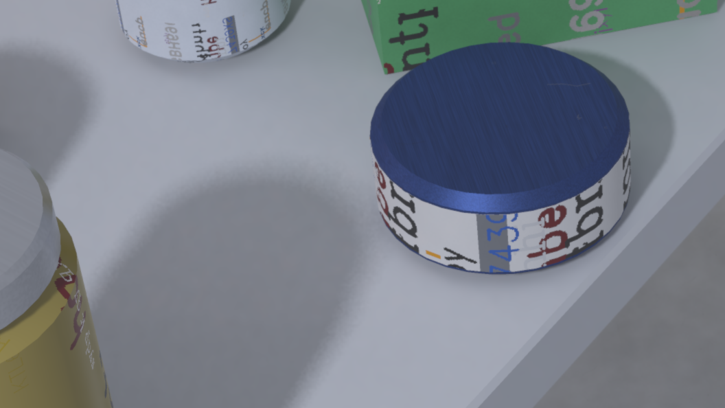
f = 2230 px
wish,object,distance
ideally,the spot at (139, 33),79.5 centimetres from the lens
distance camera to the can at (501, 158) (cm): 71.2
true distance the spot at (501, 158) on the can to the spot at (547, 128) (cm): 2
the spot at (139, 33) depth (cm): 81.3
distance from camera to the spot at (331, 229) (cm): 74.6
